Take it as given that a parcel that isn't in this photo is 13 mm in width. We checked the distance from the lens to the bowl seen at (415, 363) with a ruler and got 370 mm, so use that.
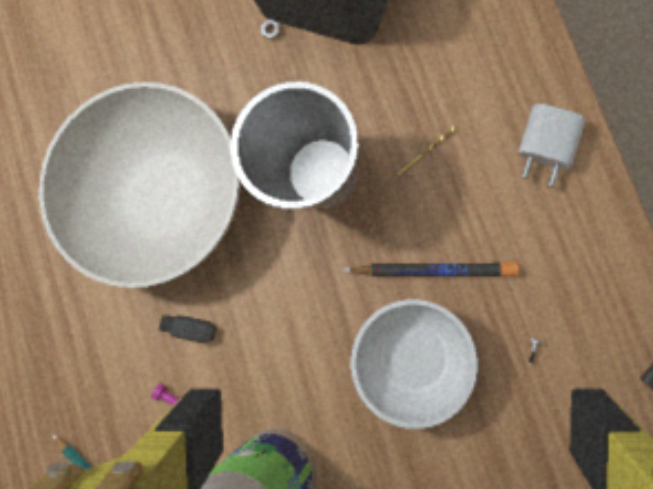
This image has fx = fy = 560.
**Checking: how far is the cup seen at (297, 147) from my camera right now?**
about 390 mm

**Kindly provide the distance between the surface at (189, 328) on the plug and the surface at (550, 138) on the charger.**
about 272 mm

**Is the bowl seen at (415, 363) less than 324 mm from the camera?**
no

